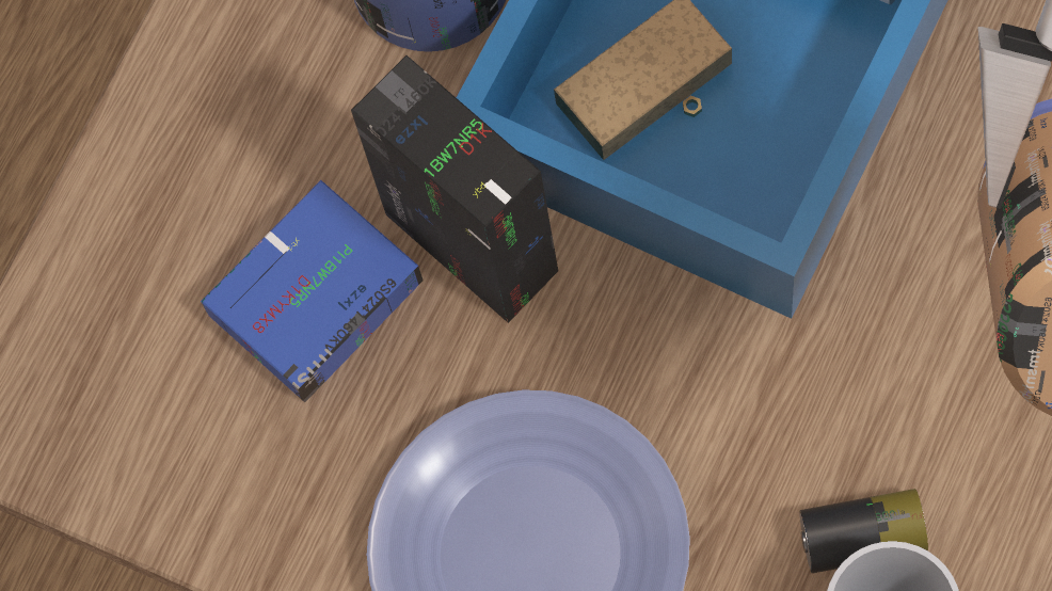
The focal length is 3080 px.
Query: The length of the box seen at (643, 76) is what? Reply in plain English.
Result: Probably 9 centimetres.
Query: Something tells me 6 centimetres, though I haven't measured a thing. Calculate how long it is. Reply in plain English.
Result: Estimated 9 centimetres.
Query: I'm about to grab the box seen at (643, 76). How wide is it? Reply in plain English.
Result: It measures about 5 centimetres.
